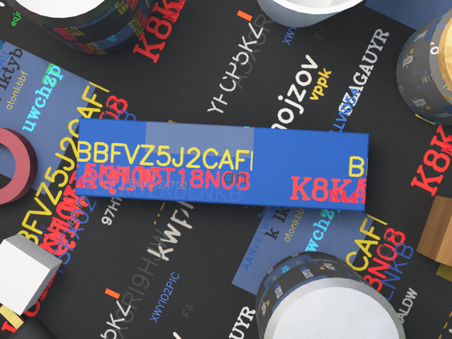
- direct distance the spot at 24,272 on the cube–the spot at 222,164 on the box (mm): 139
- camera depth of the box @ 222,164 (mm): 437
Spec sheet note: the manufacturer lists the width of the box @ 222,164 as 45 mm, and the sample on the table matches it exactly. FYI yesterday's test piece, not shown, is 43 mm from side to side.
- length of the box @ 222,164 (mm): 167
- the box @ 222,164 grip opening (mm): 45
